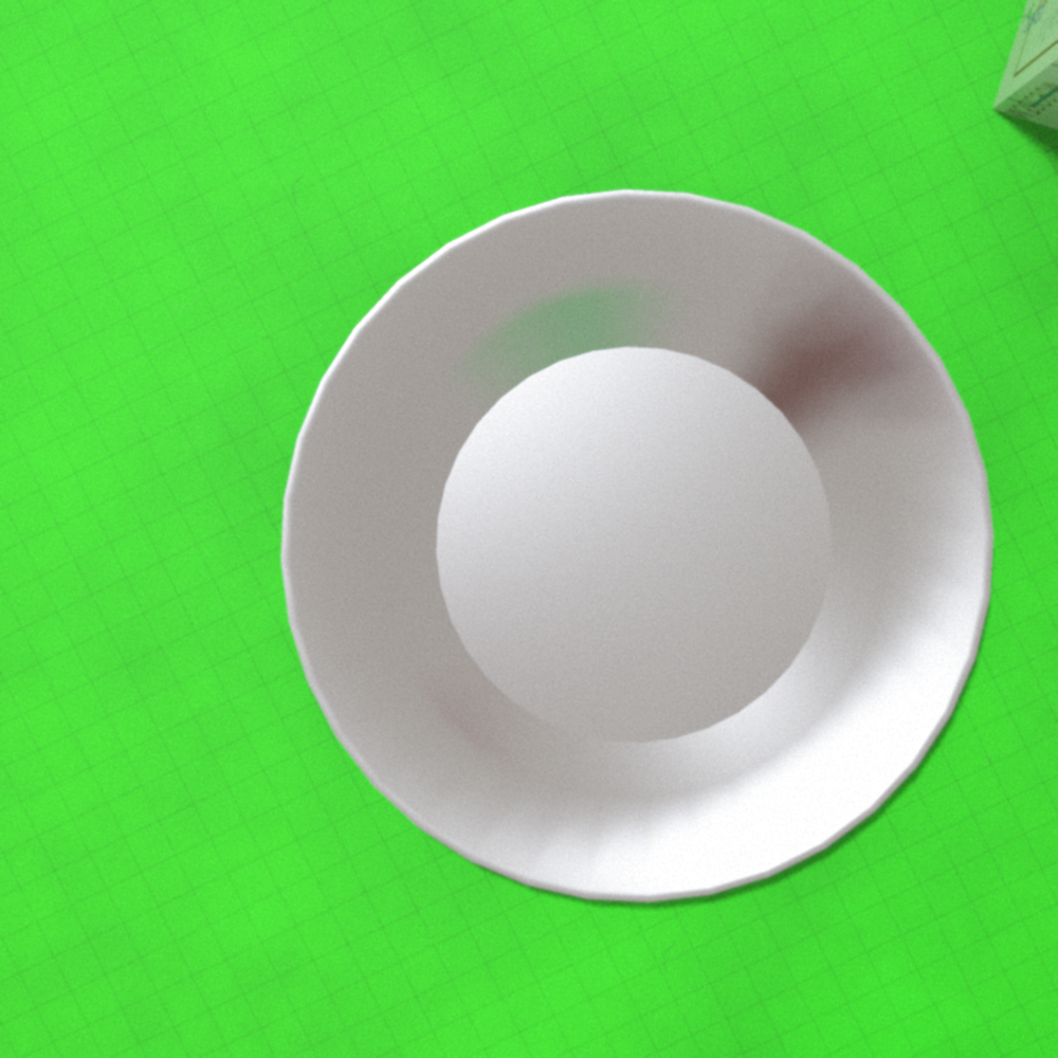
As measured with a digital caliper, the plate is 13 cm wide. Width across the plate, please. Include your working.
Real span = 13.0 cm (from the question)
There's nothing to calculate: the width is 13.0 cm.
